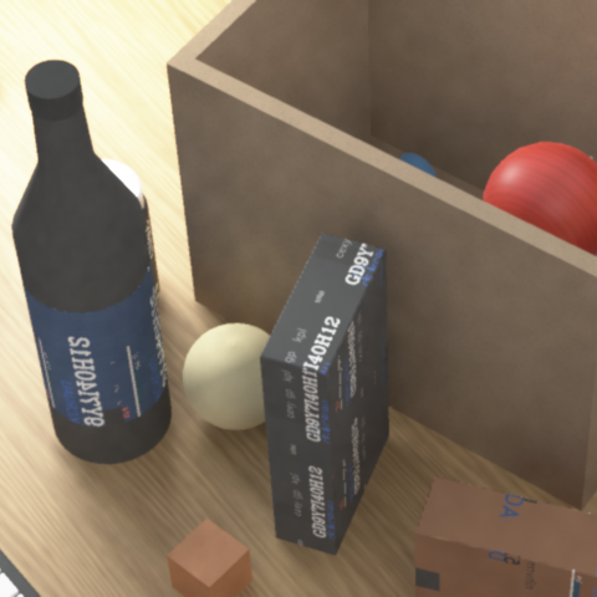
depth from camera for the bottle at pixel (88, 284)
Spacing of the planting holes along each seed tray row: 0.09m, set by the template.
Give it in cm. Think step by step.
Real size ≈ 7.5 cm
Opposite edges: (20, 274), (148, 248)
Apparent size = √((148 − 20)² + (274 − 248)²) = 131 px
Focal length ≈ 2210 px
Depth = focal length × real size / apparent size = 2210 × 7.5 / 131 = 126.5 cm
